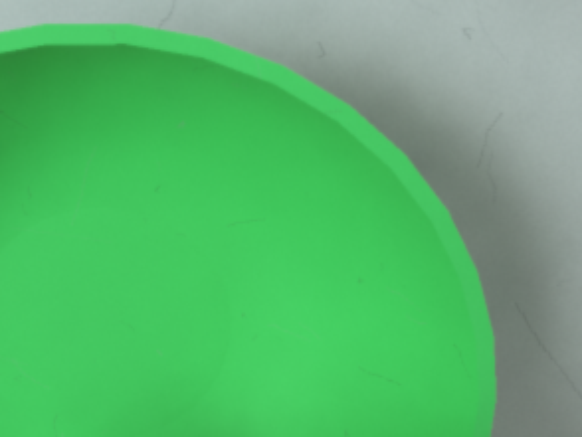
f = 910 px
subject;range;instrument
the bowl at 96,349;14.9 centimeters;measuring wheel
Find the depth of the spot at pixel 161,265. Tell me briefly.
14.6 centimeters from the camera.
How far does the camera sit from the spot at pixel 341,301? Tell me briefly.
14.4 centimeters from the camera.
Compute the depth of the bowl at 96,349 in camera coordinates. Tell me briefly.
14.9 centimeters from the camera.
